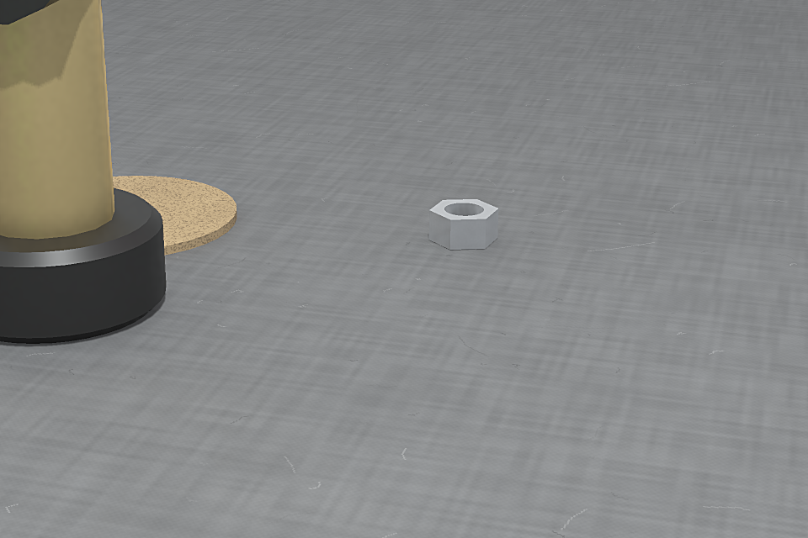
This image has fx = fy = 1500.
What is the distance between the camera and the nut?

Estimated at 62.6 centimeters.

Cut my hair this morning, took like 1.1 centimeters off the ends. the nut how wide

Probably around 2.9 centimeters.

